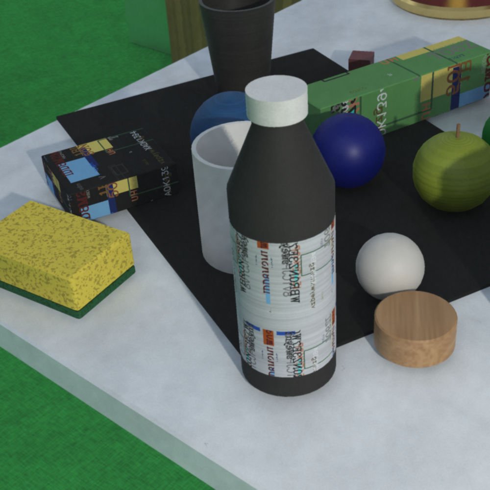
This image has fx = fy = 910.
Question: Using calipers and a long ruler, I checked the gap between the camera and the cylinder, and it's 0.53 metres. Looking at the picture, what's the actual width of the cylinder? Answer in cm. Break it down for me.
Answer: Depth = 53.0 cm, as given
Edges: (373, 327), (456, 331)
Span in pixels = sqrt((456 - 373)^2 + (331 - 327)^2) = 83 px
True span = depth * span in pixels / focal length = 53.0 * 83 / 910 = 4.8 cm
